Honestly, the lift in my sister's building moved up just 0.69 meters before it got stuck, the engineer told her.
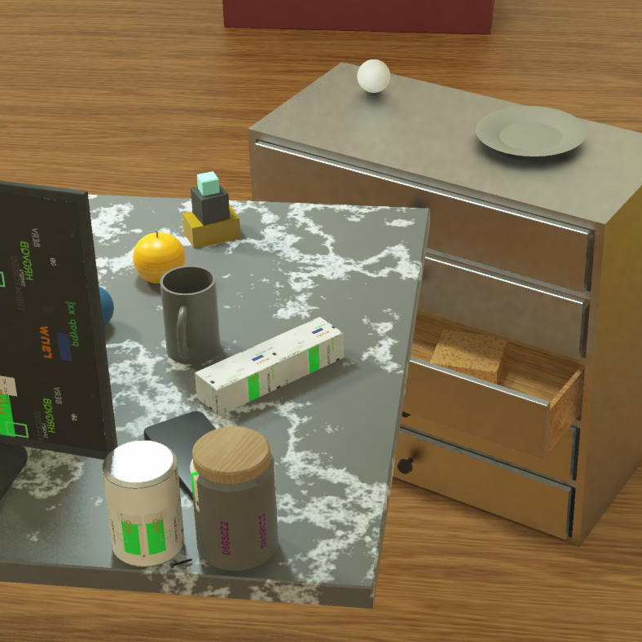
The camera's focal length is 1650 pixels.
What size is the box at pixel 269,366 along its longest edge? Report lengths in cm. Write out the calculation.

Distance ≈ 191.2 cm
Opposite edges: (198, 398), (342, 333)
Span in pixels = sqrt((342 - 198)^2 + (398 - 333)^2) = 158 px
Physical span = distance * span in pixels / focal length = 191.2 * 158 / 1650 = 18.3 cm
